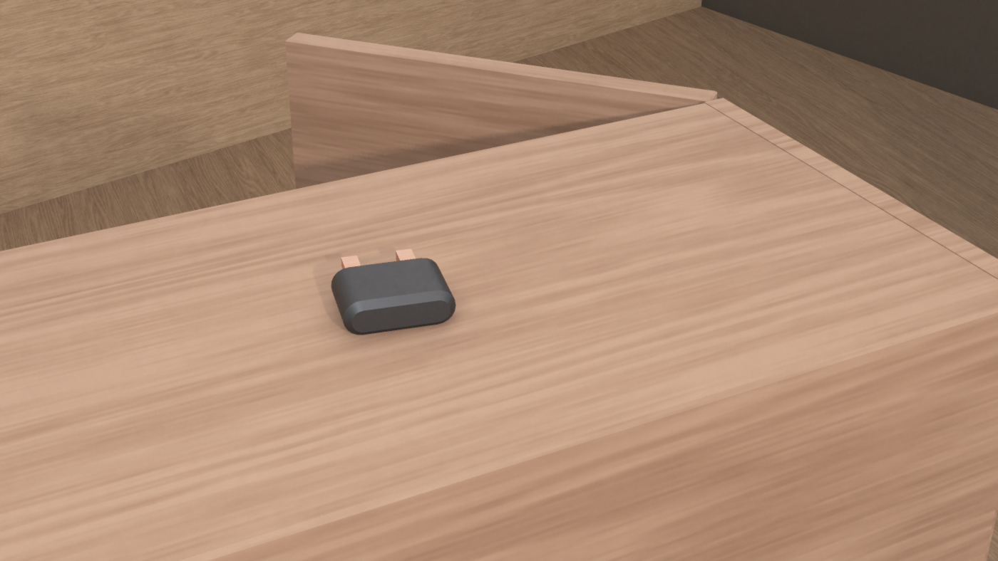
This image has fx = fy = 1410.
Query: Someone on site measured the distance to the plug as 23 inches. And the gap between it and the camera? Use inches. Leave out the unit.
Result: 23
